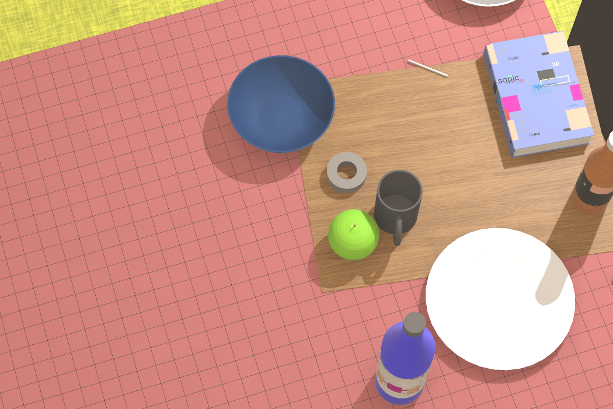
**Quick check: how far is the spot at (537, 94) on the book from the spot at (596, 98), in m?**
0.69

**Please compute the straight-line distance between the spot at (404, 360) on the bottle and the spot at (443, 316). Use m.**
0.24

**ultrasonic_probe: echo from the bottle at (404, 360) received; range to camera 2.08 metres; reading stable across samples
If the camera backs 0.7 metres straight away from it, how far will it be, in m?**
2.78

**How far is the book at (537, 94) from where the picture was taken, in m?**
2.43

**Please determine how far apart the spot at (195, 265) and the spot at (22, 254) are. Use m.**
0.27

